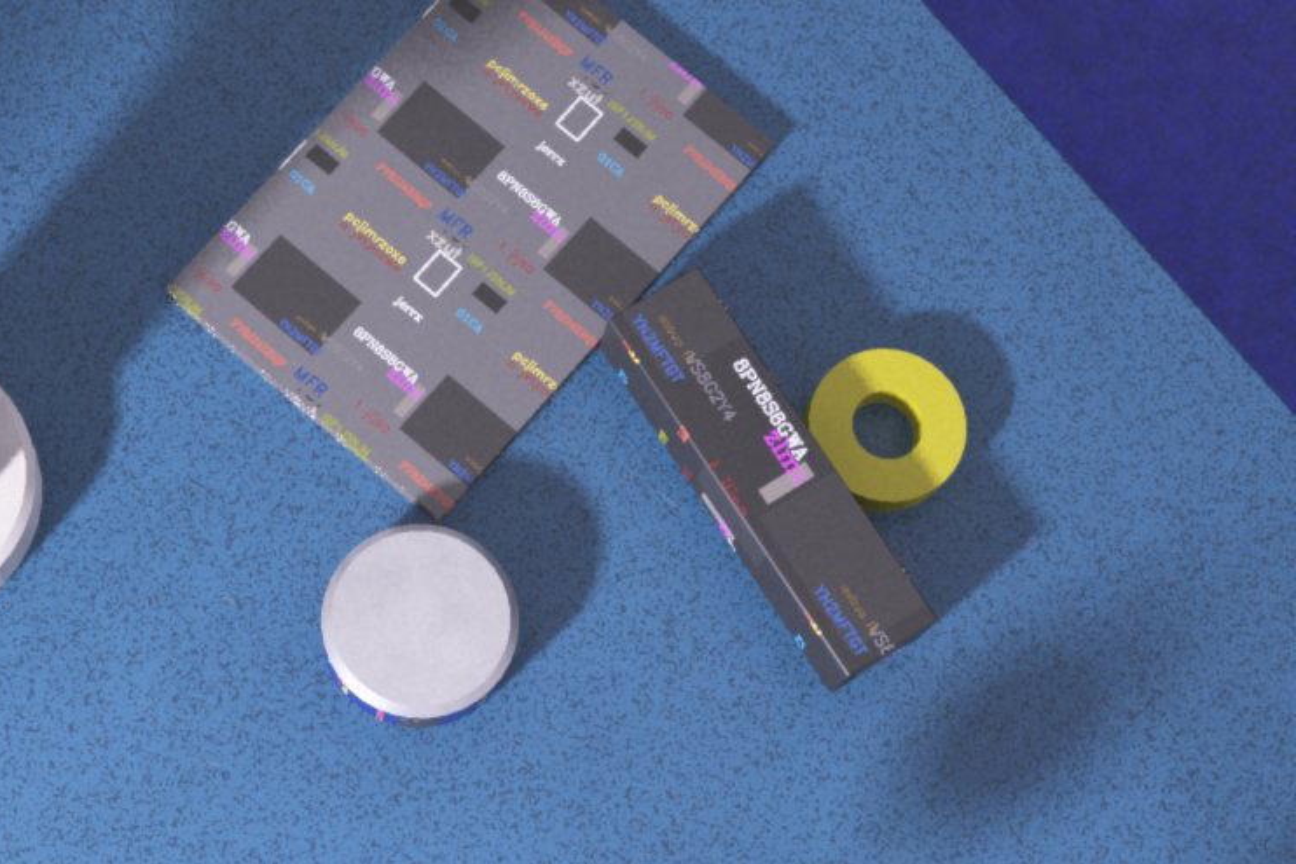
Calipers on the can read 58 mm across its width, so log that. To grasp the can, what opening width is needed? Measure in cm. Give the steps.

Real size ≈ 5.8 cm (given)
No estimate is needed, so the answer is 5.8 cm.
